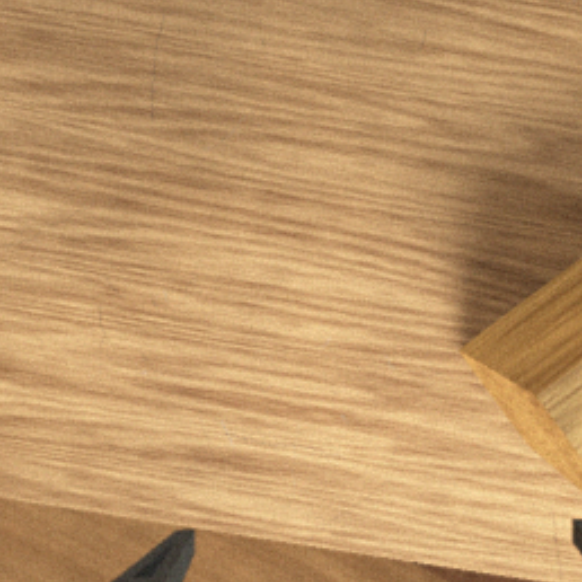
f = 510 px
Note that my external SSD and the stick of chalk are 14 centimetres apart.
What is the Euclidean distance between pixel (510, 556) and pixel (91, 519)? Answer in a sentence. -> The 3D distance between pixel (510, 556) and pixel (91, 519) comes to 50.9 centimetres.
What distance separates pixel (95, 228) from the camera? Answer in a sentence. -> The camera sees pixel (95, 228) at a depth of 19.4 centimetres.
